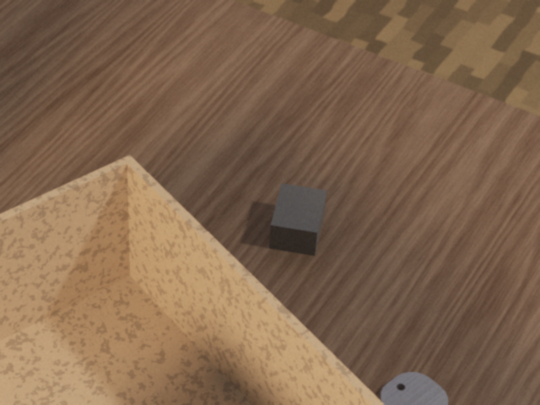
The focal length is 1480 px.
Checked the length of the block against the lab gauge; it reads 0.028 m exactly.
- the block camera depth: 0.583 m
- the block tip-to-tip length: 0.028 m
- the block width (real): 0.019 m
